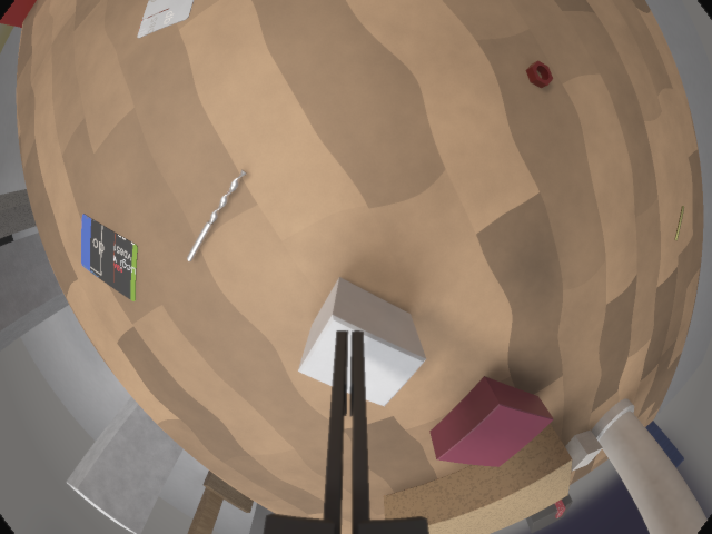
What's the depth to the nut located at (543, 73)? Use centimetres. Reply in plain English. 11.7 cm from the camera.
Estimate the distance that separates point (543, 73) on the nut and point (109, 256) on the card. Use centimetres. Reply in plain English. That's roughly 36.1 cm.
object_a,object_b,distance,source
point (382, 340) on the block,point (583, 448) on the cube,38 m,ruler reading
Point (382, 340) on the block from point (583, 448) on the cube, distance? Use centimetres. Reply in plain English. 38 m can't be right. It looks like about 38 cm.
